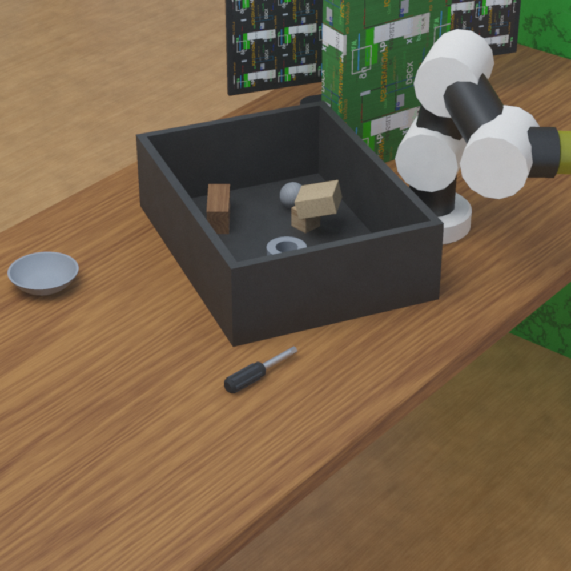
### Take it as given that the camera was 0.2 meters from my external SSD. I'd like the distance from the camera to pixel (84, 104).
Around 4 meters.

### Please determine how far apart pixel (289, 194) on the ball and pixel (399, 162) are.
I get 0.2 meters.

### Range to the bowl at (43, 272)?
2.1 meters, roughly.

